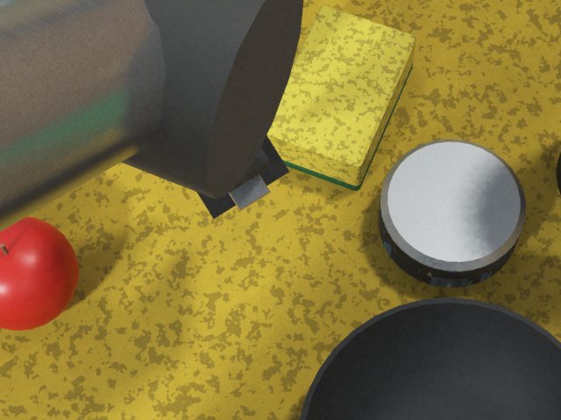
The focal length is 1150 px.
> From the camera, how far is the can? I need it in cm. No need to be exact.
66 cm.
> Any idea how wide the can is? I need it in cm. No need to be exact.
8 cm.
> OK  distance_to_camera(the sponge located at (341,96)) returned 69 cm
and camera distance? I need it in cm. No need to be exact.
69 cm.
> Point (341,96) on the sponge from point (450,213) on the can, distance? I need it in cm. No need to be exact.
10 cm.
